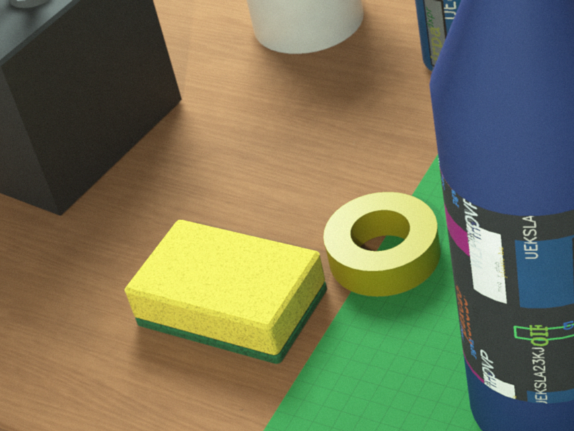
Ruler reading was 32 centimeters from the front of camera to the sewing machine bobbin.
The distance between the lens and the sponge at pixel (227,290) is 66.4 centimeters.
